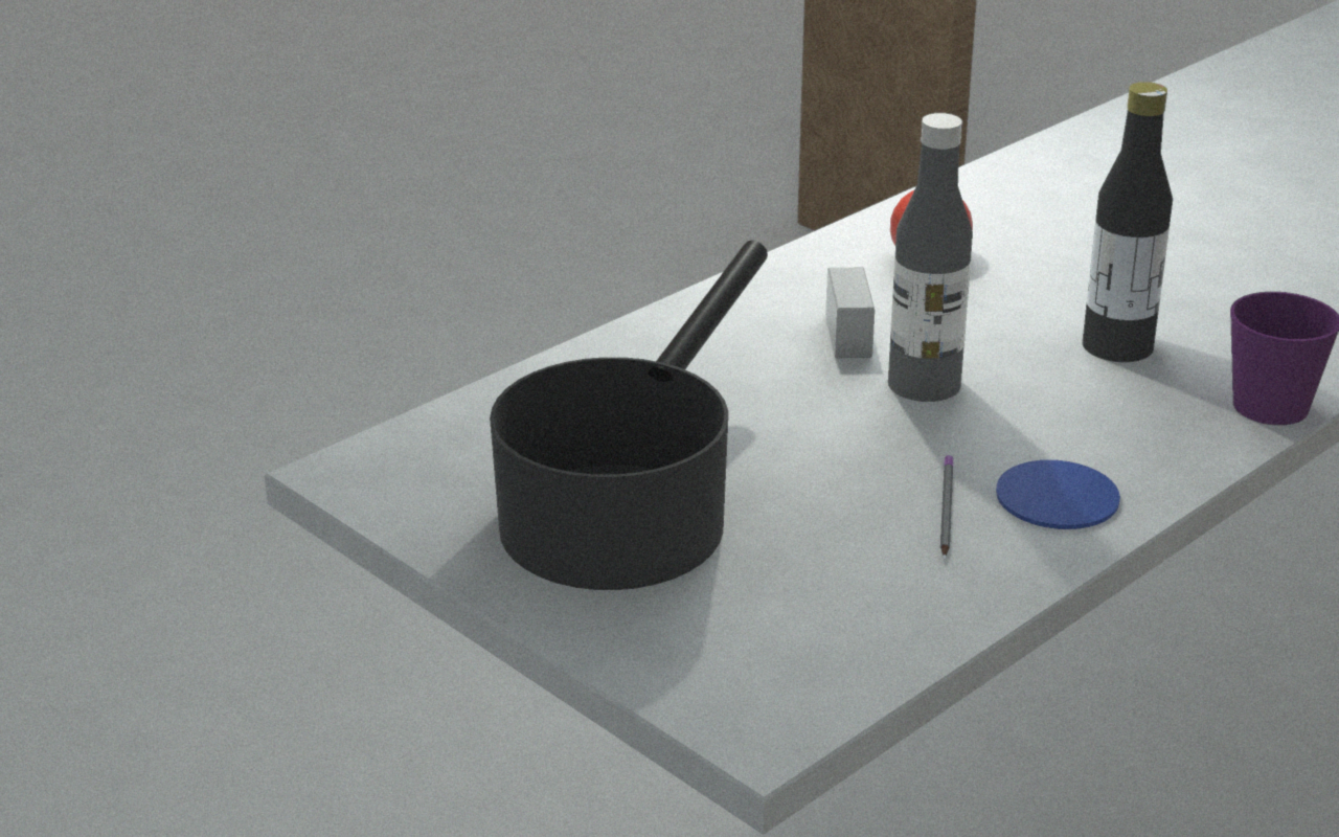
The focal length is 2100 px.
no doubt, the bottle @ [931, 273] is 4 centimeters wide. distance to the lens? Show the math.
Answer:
Real size ≈ 4.0 cm (your figure)
Endpoints: (895, 254), (969, 260)
Size in the image = √((969 − 895)² + (260 − 254)²) = 74 px
Depth = focal length × real size ÷ size in the image = 2100 × 4.0 ÷ 74 = 113.5 cm
